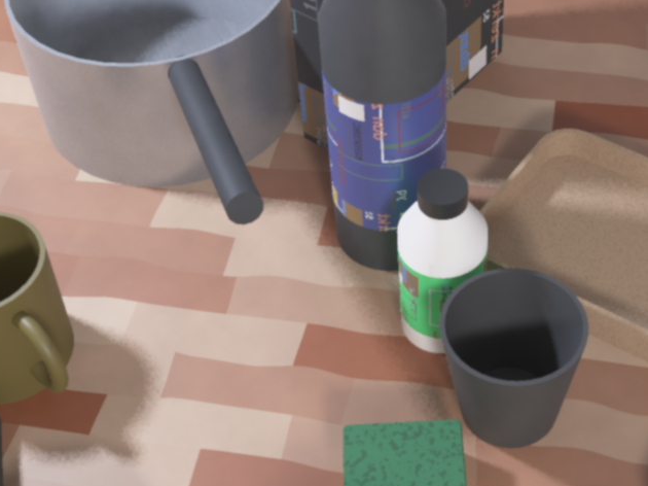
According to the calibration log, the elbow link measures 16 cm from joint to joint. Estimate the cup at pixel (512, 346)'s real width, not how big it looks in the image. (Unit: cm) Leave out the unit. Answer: 8
